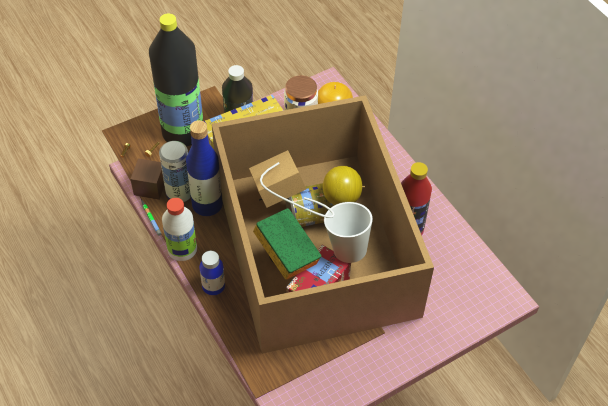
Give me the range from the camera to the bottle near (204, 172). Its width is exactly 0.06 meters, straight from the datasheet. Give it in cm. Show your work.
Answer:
Actual size ≈ 6.0 cm (given)
Opposite edges: (187, 170), (219, 166)
Size in pixels = sqrt((219 - 187)^2 + (170 - 166)^2) = 32 px
Focal length ≈ 970 px
Depth = focal length * actual size / size in pixels = 970 * 6.0 / 32 = 181.9 cm
